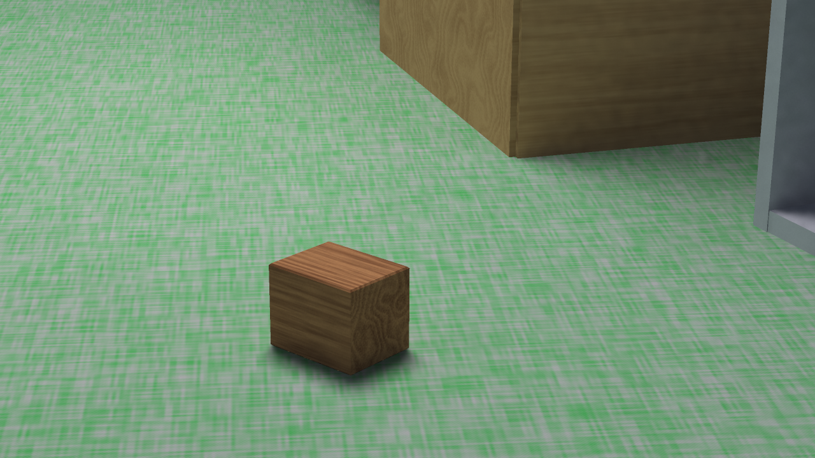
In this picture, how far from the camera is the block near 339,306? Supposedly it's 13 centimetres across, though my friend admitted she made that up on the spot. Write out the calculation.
Physical size: about 5.4 cm
Edge pixels: (270, 308), (409, 308)
Apparent size = 409 - 270 = 139 px
Focal length: about 1630 px
Distance = focal length * physical size / apparent size = 1630 * 5.4 / 139 = 63.3 cm
